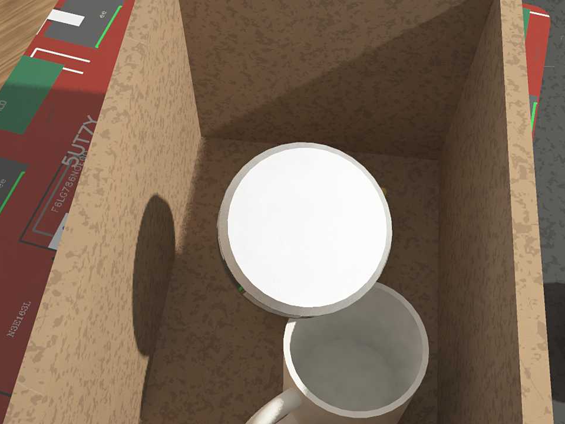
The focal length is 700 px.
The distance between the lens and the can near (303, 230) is 13.2 in.
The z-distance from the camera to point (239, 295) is 18.3 in.
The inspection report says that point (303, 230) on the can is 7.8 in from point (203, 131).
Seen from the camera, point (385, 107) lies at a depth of 17.6 in.
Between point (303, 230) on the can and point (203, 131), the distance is 7.8 in.
